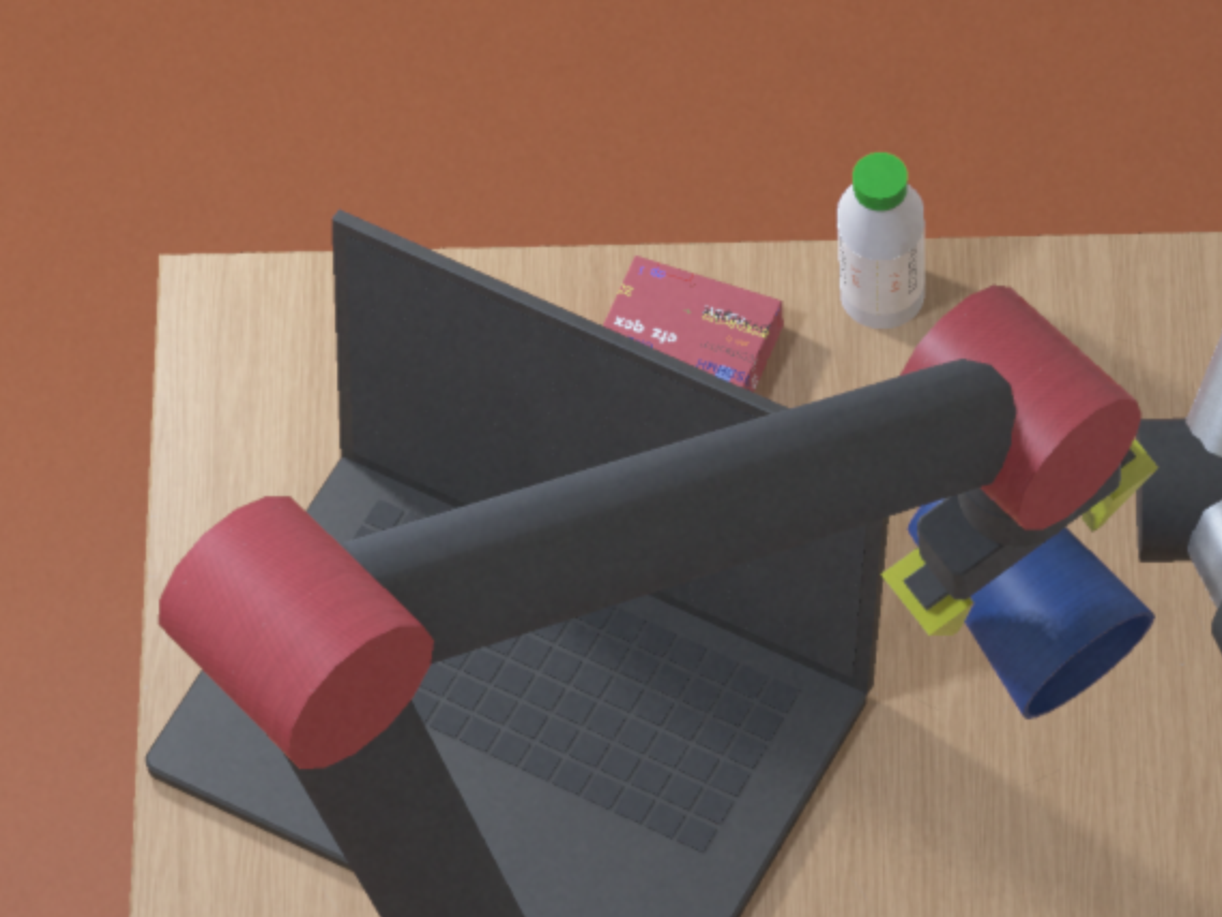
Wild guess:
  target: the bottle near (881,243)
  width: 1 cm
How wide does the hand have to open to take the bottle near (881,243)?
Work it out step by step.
Distance ≈ 313.8 cm
Edge pixels: (838, 241), (922, 239)
Size in pixels = sqrt((922 - 838)^2 + (241 - 239)^2) = 84 px
Focal length ≈ 5700 px
Real size = distance * size in pixels / focal length = 313.8 * 84 / 5700 = 4.6 cm
